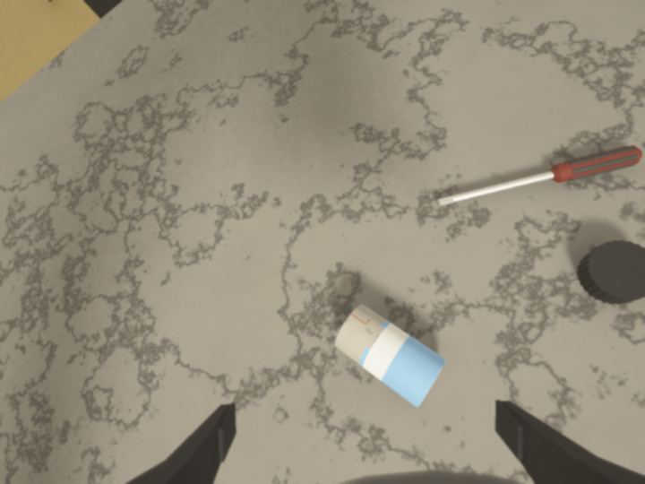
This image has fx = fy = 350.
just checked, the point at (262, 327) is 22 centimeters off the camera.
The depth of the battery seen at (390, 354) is 17 centimeters.
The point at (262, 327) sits 22 centimeters from the camera.
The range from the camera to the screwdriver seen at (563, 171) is 19 centimeters.
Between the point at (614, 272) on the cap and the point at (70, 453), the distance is 33 centimeters.
